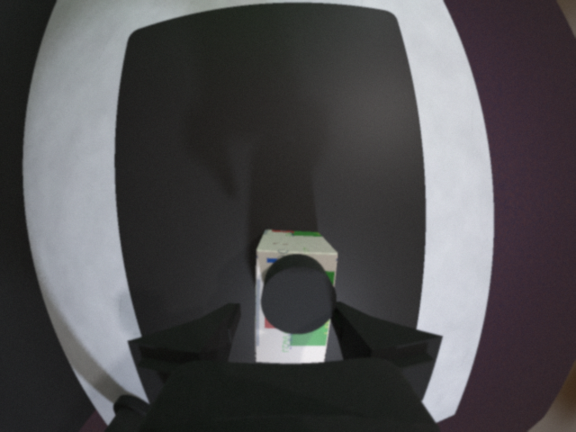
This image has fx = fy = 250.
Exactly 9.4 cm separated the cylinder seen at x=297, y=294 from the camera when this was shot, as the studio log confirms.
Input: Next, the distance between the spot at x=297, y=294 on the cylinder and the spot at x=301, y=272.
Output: 1 cm.
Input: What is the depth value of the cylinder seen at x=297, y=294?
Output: 9.4 cm.
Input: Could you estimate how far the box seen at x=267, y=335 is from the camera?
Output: 11.7 cm.
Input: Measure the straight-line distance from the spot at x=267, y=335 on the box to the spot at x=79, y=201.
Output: 20.8 cm.
